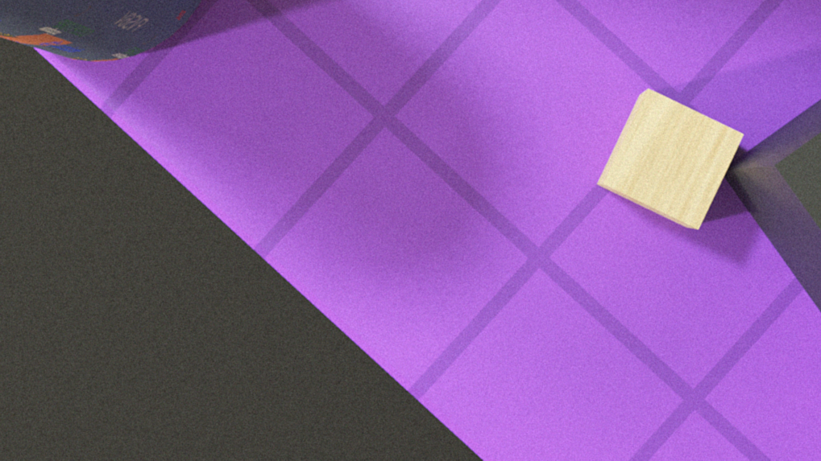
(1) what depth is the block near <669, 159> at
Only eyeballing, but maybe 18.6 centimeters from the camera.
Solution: Depth: 35.1 centimeters.
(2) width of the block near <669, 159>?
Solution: My estimate is 2.3 centimeters.
